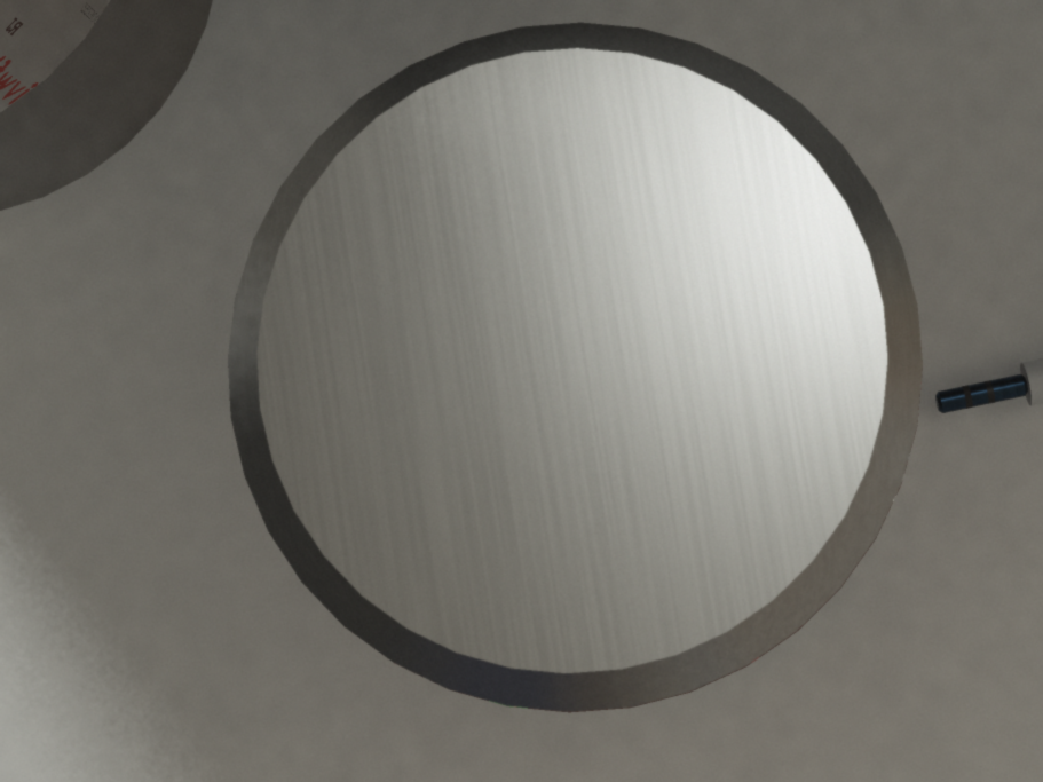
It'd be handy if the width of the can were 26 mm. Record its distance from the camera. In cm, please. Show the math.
Real span ≈ 7.3 cm
Edge pixels: (330, 611), (819, 122)
Apparent span = √((819 - 330)² + (611 - 122)²) = 692 px
Focal length ≈ 2180 px
Distance from the camera = focal length · real span / apparent span = 2180 · 7.3 / 692 = 23.0 cm
